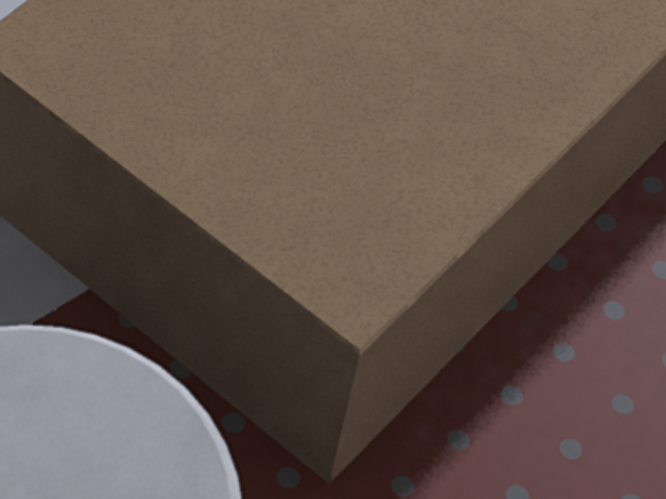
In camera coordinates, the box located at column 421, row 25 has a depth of 492 mm.
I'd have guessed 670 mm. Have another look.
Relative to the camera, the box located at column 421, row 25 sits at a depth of 492 mm.
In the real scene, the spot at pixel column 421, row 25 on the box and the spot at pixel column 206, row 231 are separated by 83 mm, point to point.
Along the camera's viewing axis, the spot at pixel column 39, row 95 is 466 mm out.
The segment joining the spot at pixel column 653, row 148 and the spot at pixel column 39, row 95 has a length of 177 mm.
